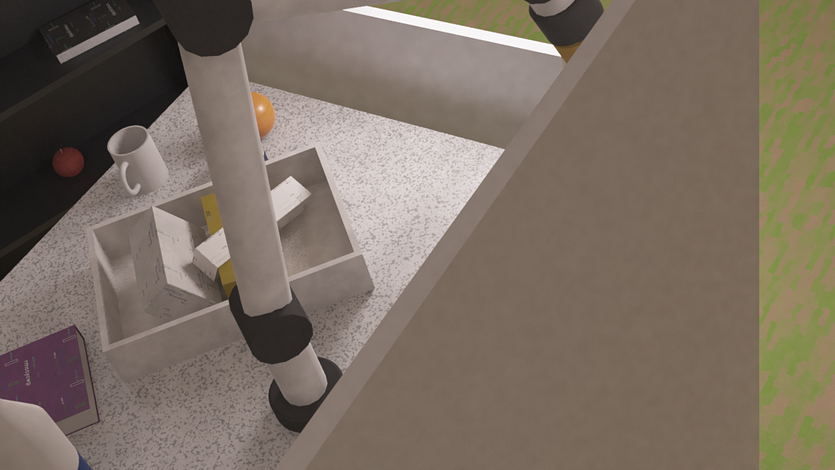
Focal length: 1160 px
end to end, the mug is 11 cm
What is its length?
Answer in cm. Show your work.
Real size ≈ 11.0 cm (as stated)
No estimate is needed, so the answer is 11.0 cm.
